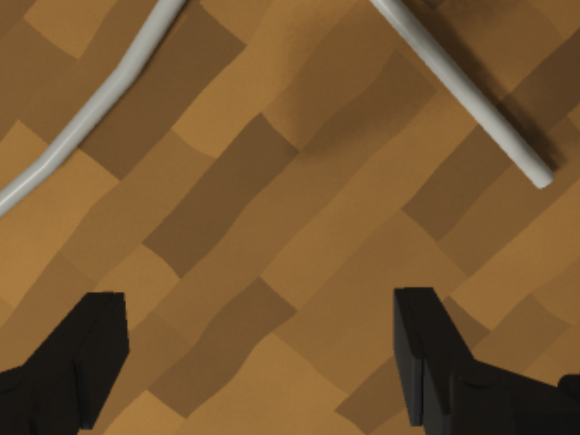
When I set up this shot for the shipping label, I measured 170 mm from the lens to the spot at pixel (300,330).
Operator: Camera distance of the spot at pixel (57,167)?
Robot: The camera is 157 mm from the spot at pixel (57,167).
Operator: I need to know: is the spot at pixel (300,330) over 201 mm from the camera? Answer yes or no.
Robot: no
